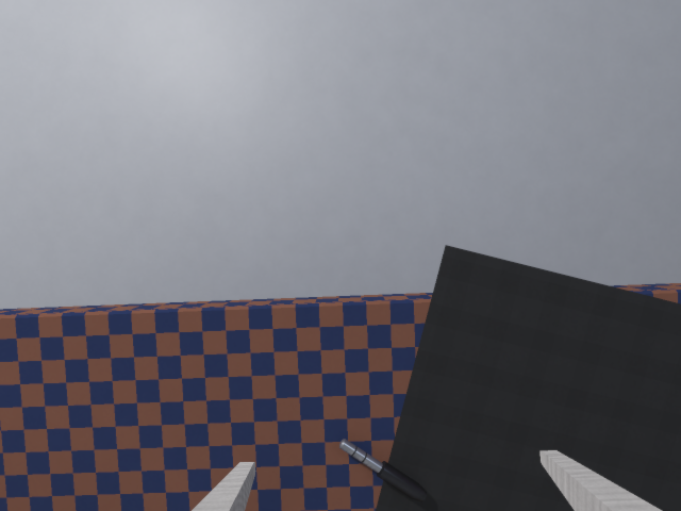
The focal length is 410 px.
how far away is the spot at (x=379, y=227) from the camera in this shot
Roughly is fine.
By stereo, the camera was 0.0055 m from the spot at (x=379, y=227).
Roughly 1.12 m. The 0.0055 m figure must have the wrong number or unit.
